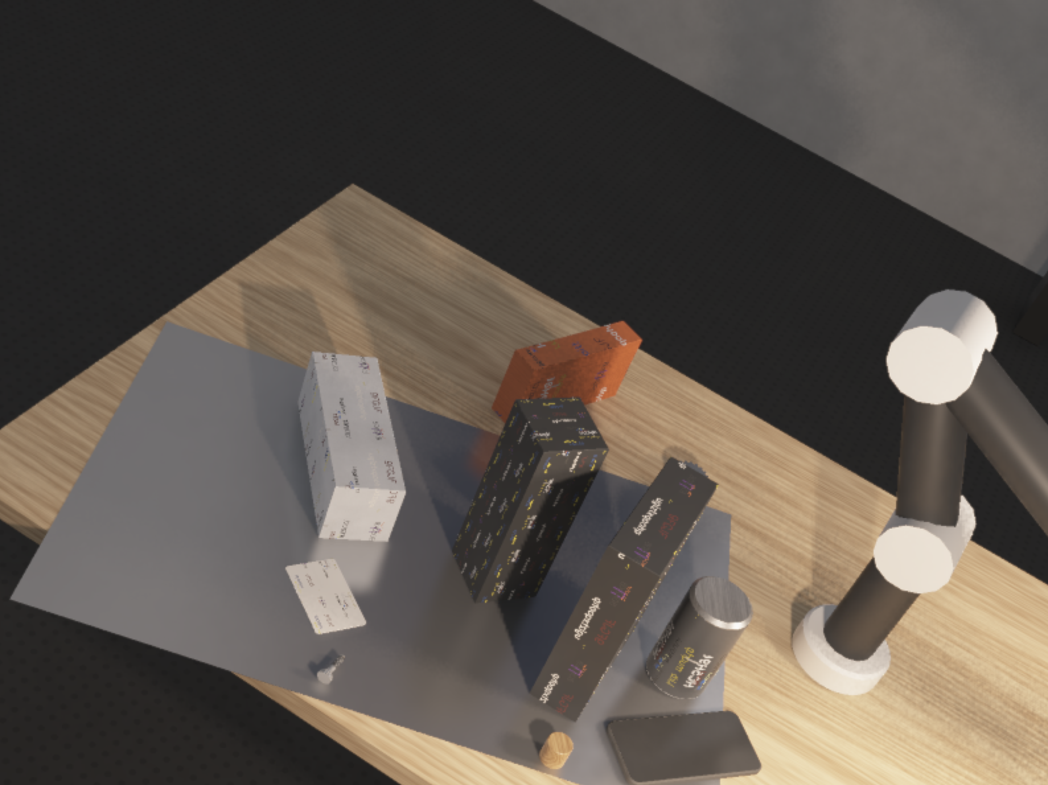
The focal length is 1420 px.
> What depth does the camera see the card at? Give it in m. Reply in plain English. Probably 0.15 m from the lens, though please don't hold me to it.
The card has a depth from the camera of 1.4 m.
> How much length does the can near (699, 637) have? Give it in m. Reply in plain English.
Along its longest axis, the can near (699, 637) measures 0.13 m.
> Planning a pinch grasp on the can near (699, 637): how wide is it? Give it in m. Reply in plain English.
The true width of the can near (699, 637) is 0.06 m.
